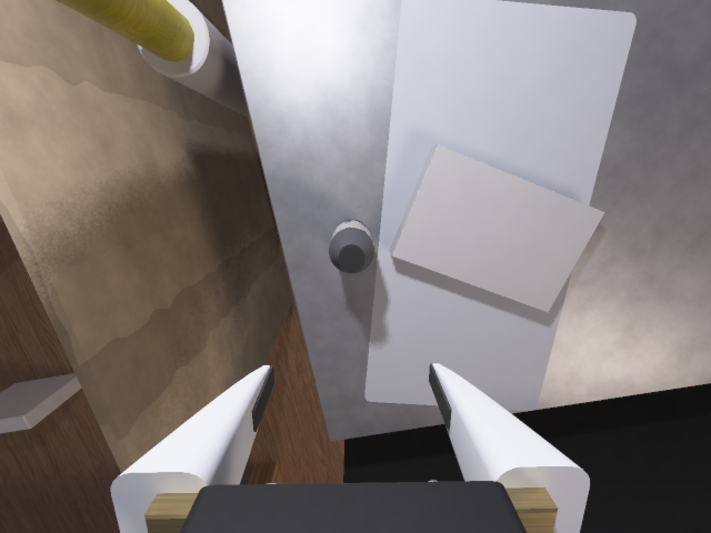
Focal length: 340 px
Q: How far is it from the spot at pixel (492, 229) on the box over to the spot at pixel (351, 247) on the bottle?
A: 0.215 m
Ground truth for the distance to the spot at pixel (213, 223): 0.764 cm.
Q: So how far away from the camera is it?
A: That 0.764 cm doesn't fit this picture. I'd estimate 0.764 m.
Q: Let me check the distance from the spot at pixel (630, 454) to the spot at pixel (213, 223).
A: 0.987 m
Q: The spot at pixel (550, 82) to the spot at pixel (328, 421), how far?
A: 0.613 m
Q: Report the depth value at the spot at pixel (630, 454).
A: 0.669 m
